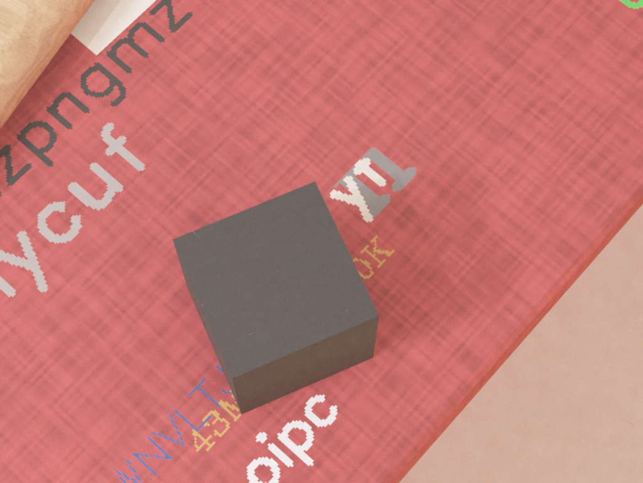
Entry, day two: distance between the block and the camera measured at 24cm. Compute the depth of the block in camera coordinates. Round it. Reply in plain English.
That's 24cm.

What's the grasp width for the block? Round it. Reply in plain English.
3cm

